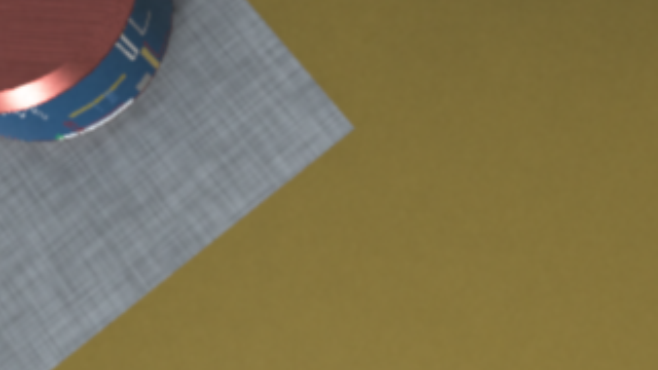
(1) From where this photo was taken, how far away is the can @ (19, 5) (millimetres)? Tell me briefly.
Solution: 233 mm or so.
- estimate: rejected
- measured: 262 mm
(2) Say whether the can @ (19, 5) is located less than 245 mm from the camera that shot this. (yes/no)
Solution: no
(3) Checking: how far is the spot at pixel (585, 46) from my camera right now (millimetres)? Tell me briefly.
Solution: 265 mm from the camera.
